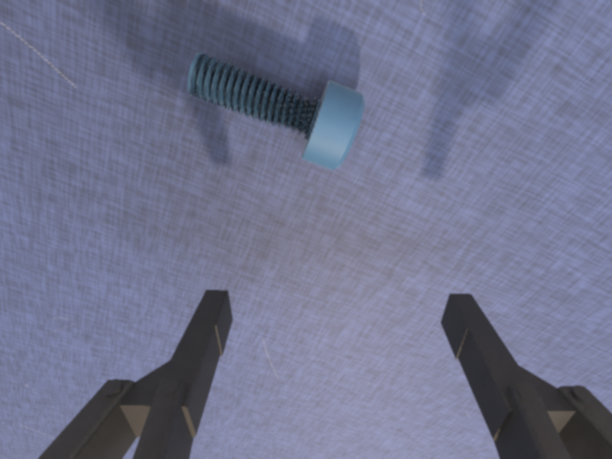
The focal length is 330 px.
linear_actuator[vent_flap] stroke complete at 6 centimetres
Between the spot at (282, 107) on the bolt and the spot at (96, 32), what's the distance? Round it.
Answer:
~8 centimetres.
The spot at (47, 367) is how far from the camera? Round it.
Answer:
~25 centimetres.
